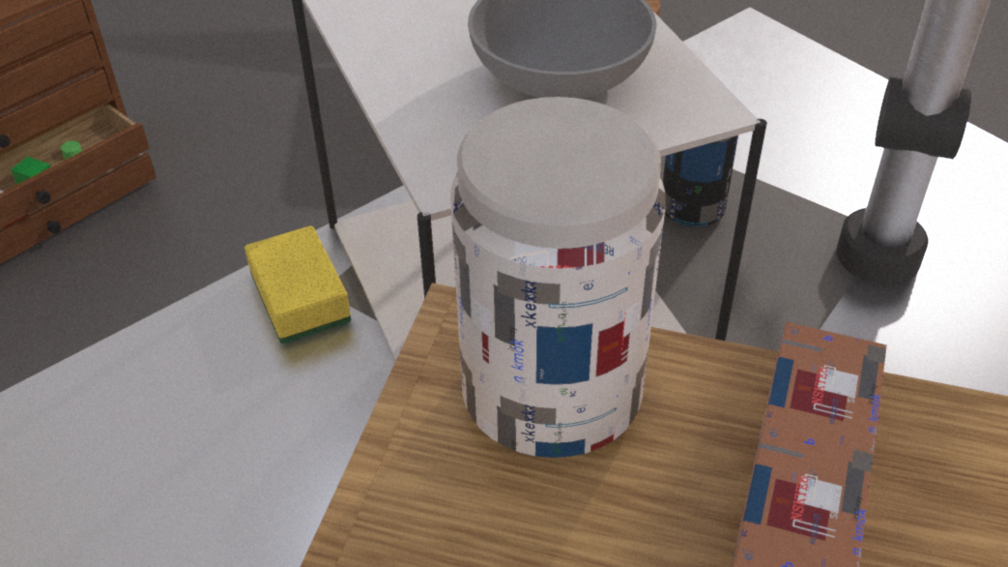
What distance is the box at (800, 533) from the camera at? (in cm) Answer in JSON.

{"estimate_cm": 42.4}

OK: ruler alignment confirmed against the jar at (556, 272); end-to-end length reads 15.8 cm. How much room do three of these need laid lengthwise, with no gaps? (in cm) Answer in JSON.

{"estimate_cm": 47.4}

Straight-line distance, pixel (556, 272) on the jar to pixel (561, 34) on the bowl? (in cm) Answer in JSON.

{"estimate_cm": 41.7}

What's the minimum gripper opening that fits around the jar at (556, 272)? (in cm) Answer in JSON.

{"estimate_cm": 8.1}

